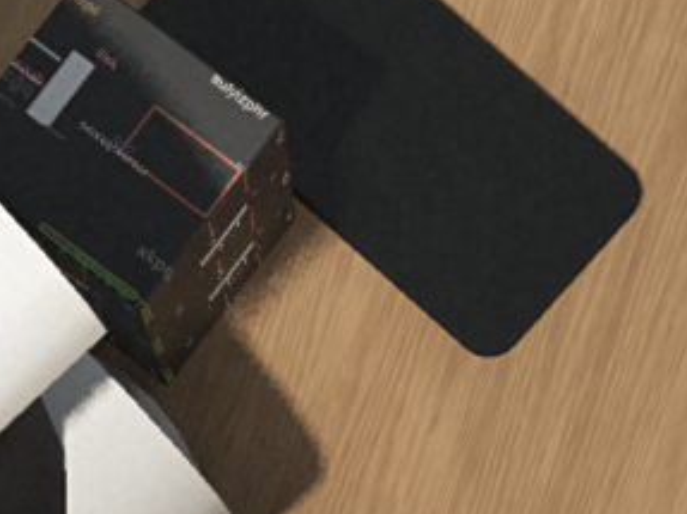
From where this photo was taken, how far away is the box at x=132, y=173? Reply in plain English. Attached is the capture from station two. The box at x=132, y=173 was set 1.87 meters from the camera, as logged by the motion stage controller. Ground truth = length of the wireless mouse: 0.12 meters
Measured from the camera, the box at x=132, y=173 is 1.87 meters away.
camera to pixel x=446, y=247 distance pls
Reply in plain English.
Relative to the camera, pixel x=446, y=247 sits at a depth of 2.11 meters.
